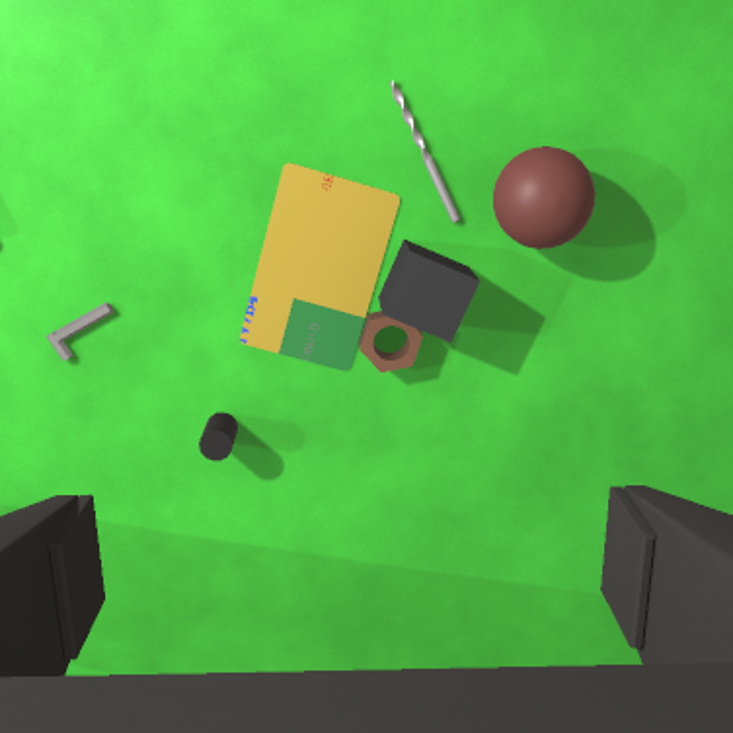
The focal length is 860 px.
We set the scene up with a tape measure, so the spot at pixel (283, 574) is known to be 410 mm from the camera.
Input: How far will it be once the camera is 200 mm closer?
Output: 210 mm
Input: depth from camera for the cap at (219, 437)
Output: ~364 mm
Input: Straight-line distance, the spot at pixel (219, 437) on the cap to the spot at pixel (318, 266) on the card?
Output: ~84 mm
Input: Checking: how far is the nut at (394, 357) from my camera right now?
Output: ~372 mm
